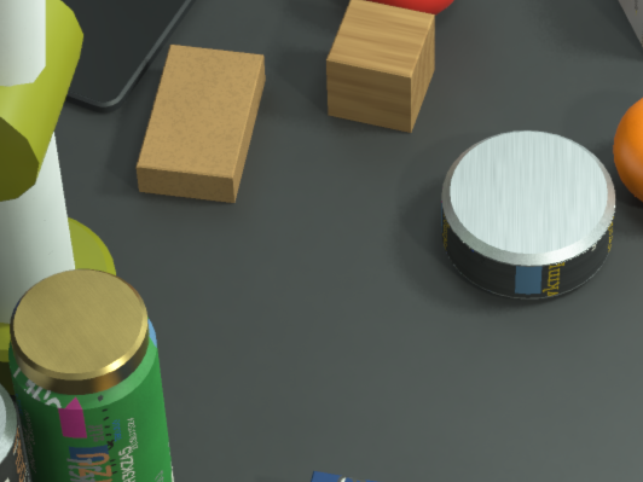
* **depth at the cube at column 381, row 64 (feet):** 5
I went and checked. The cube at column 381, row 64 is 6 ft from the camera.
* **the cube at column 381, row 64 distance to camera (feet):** 6
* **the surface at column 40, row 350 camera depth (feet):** 5
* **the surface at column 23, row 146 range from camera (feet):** 5
